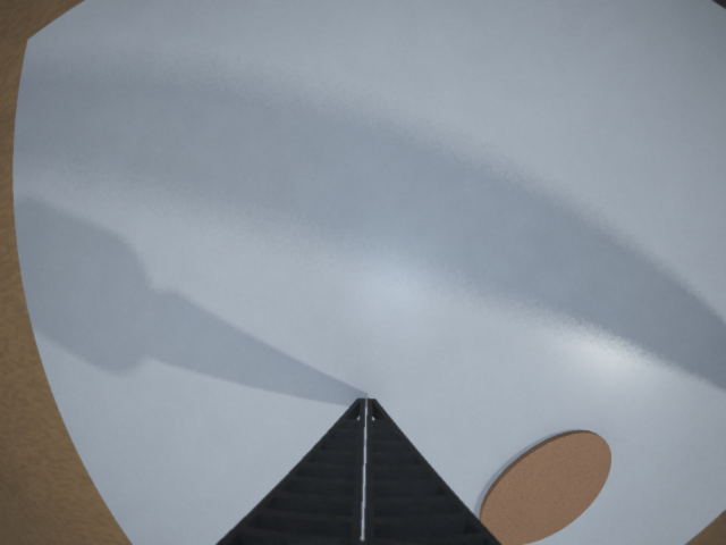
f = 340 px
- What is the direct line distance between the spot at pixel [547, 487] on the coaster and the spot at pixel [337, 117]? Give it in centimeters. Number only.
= 24.1
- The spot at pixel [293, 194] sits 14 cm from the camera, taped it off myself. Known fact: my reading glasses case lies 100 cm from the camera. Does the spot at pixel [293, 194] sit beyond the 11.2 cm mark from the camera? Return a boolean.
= True
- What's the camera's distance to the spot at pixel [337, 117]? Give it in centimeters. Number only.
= 13.7
